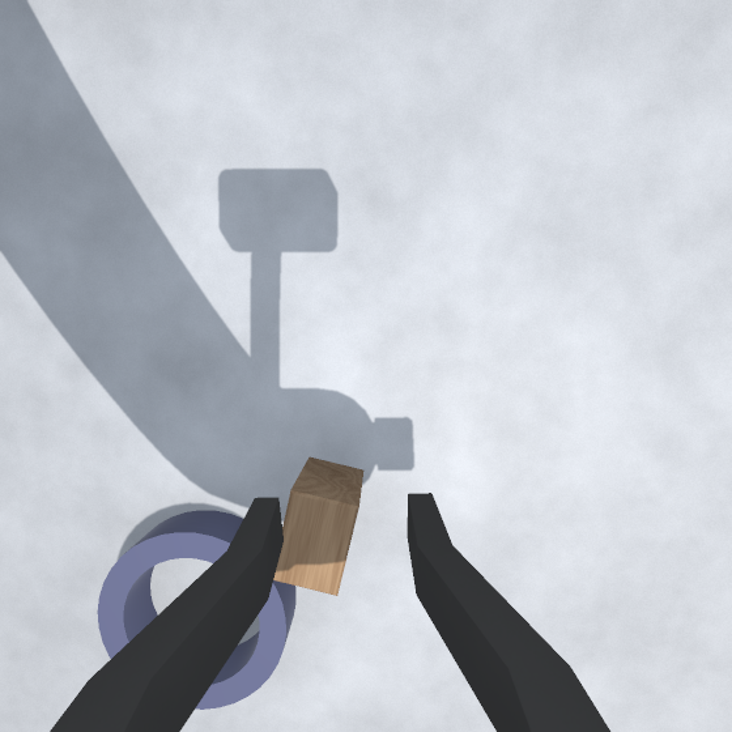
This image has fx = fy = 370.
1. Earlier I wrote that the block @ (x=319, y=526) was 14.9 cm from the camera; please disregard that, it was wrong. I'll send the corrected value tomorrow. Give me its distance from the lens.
around 17.1 cm
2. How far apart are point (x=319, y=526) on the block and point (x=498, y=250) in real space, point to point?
around 16.6 cm
